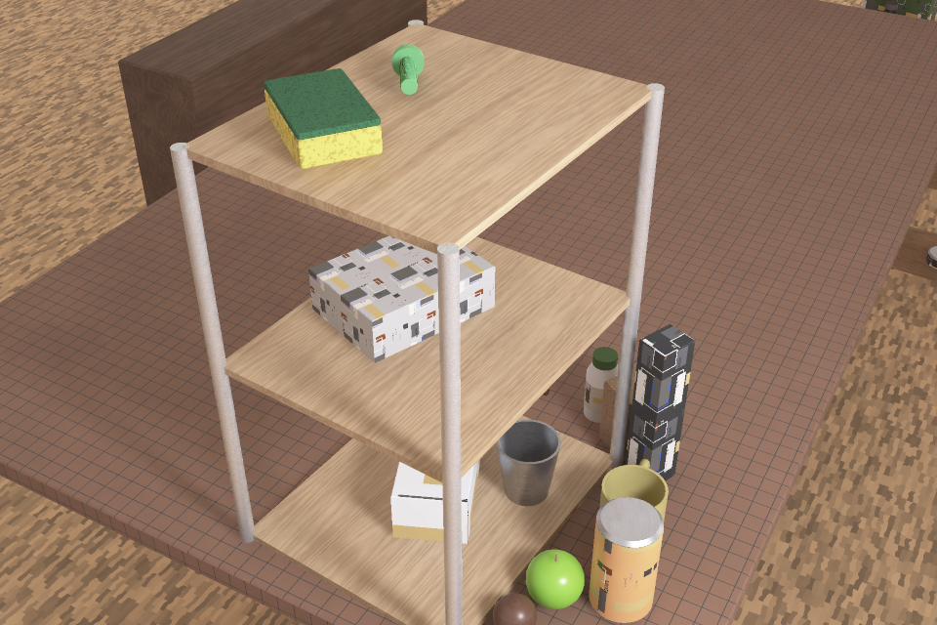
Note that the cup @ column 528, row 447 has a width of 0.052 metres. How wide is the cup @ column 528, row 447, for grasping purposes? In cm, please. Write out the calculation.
Physical size = 5.2 cm (from the question)
There's nothing to calculate: the width is 5.2 cm.
